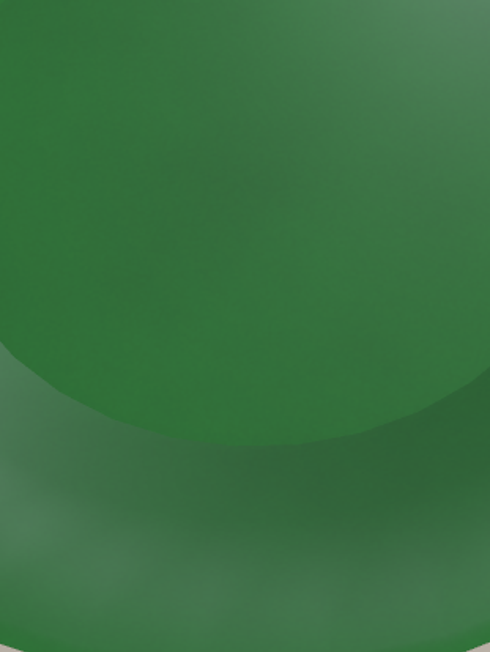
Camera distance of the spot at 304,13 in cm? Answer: about 30.2 cm
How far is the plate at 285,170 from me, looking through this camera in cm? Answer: about 28.7 cm
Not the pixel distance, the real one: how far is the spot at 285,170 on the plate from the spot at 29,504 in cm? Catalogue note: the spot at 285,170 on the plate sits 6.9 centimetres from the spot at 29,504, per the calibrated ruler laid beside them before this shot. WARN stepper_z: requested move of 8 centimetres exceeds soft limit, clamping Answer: 6.9 cm
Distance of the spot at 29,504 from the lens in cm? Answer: about 25.7 cm
